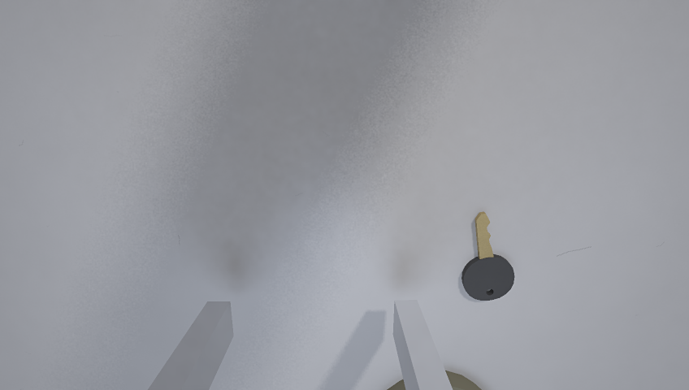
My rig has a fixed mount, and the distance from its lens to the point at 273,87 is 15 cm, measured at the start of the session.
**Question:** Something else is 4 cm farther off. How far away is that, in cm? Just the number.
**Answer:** 19

